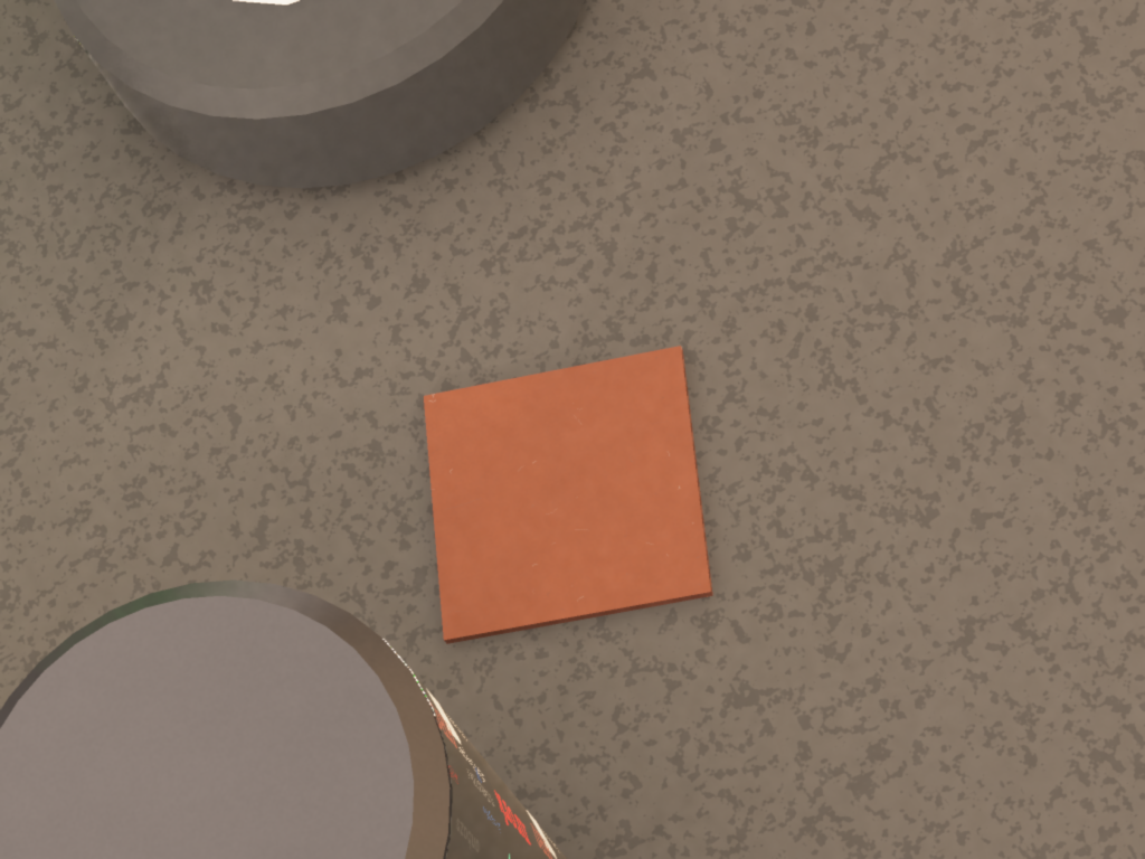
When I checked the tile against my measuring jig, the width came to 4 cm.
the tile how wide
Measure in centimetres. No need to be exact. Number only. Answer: 4
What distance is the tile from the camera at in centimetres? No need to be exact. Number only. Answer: 48
